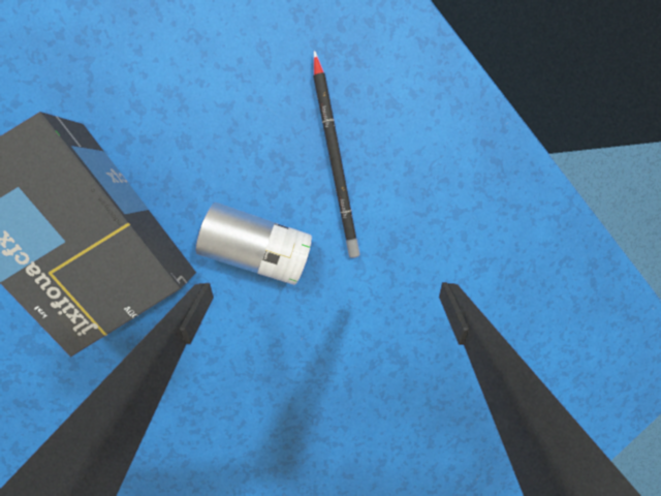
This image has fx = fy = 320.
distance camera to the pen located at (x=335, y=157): 20cm
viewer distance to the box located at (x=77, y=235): 16cm
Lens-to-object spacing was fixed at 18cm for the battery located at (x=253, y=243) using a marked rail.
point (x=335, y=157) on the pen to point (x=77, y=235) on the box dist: 15cm
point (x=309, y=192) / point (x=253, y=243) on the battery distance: 5cm
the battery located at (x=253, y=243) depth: 18cm
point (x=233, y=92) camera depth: 19cm
